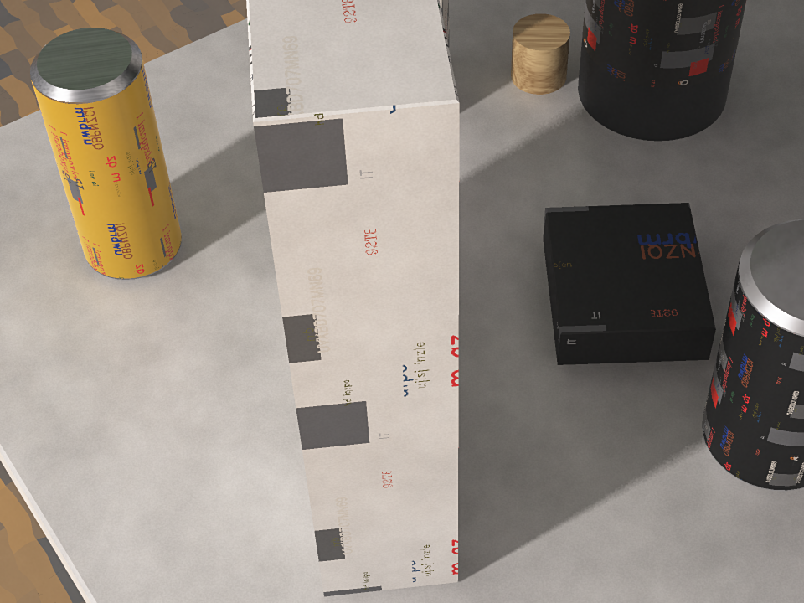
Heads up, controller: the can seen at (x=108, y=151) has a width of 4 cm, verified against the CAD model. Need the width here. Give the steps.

Actual size ≈ 4.0 cm (from the question)
There's nothing to calculate: the width is 4.0 cm.
